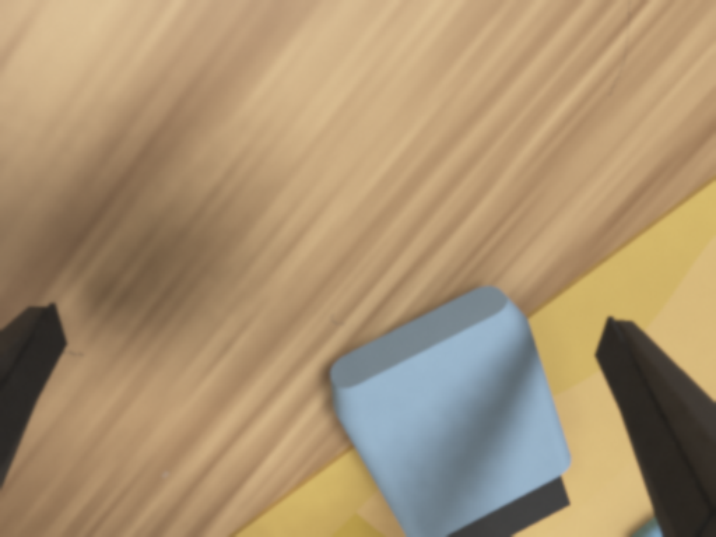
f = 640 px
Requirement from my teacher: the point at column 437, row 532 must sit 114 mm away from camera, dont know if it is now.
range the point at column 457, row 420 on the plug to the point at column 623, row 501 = 63 mm
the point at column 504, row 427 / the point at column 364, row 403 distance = 27 mm
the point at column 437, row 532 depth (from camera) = 118 mm
